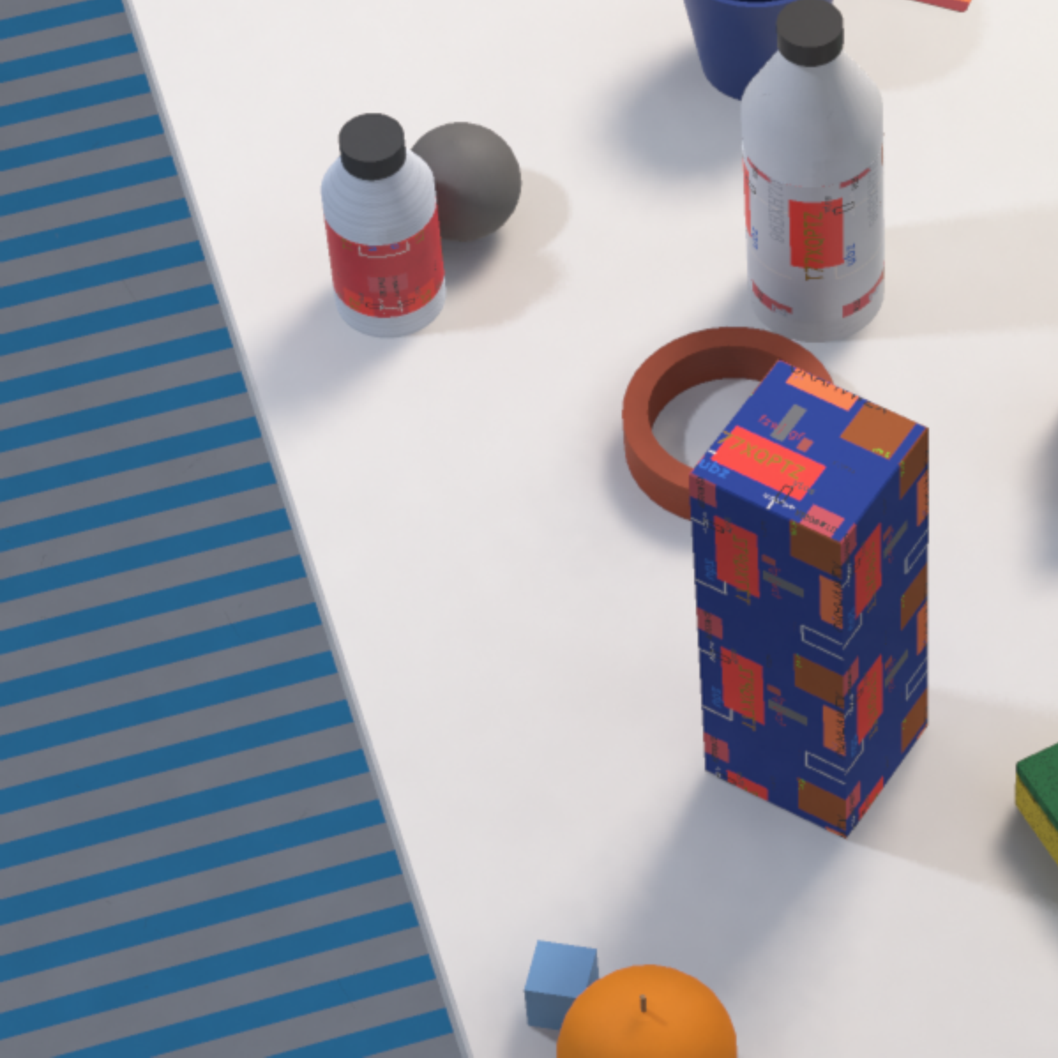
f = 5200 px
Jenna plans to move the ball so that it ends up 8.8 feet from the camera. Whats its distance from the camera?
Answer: 8 feet
